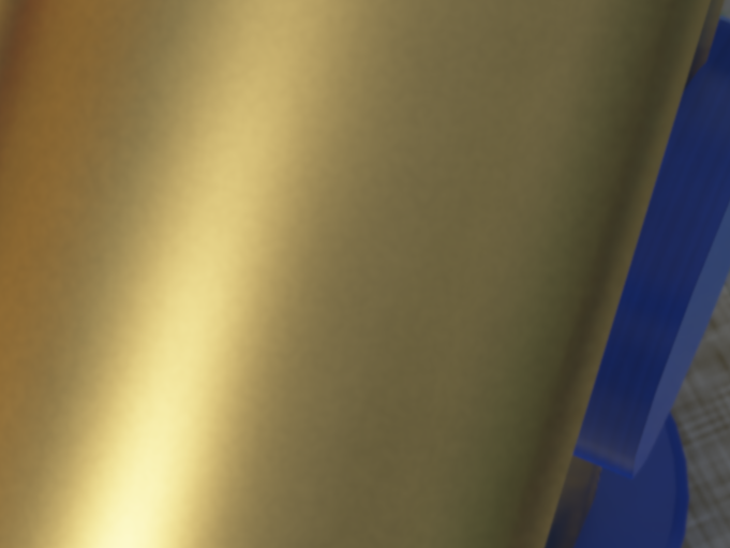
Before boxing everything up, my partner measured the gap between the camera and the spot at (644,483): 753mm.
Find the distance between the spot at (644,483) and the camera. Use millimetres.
753mm
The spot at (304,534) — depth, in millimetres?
263mm
